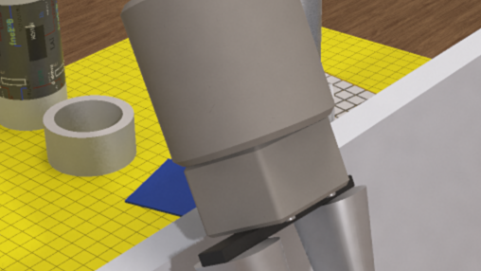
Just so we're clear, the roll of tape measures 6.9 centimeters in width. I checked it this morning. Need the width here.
6.9 centimeters
